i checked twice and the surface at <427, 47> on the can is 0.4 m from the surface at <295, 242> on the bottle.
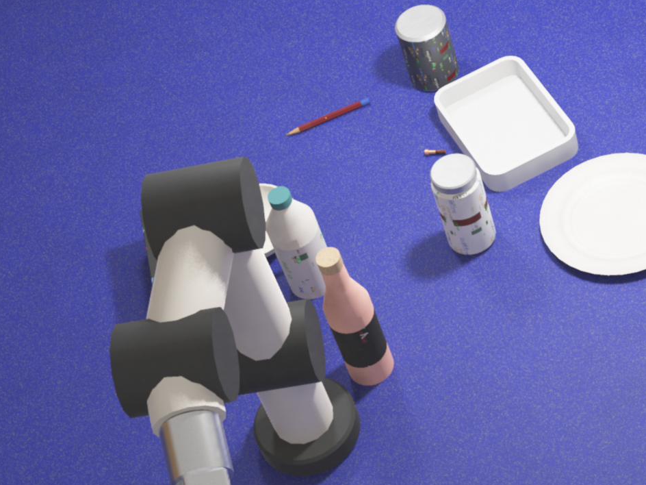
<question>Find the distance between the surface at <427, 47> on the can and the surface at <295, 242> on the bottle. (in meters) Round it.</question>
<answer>0.4 m.</answer>
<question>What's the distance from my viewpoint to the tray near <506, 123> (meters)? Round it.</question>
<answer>Around 2.5 m.</answer>
